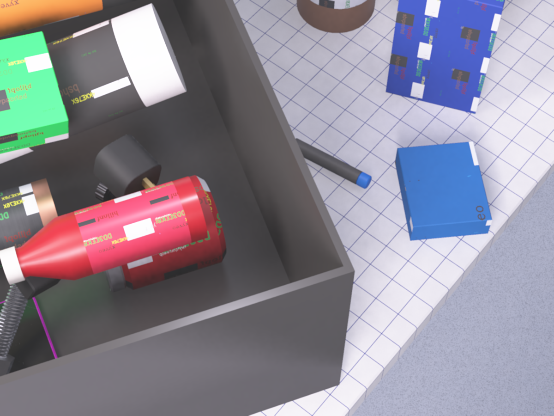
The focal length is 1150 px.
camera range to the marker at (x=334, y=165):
1.163 m
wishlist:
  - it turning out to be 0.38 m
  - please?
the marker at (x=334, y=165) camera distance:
1.163 m
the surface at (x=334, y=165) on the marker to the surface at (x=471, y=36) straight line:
0.185 m
